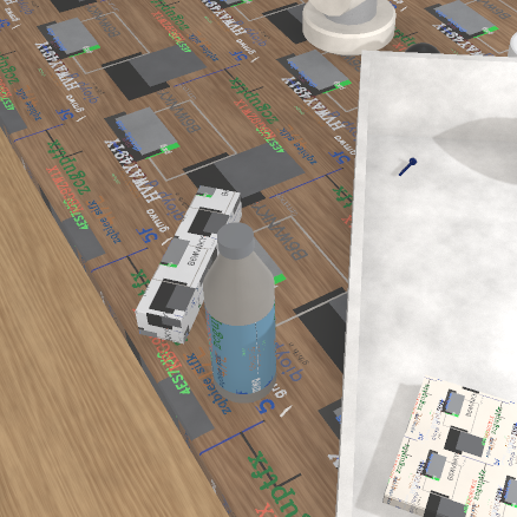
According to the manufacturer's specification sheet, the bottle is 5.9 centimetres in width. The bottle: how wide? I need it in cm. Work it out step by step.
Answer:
Actual size = 5.9 cm (given)
Answer: 5.9 cm
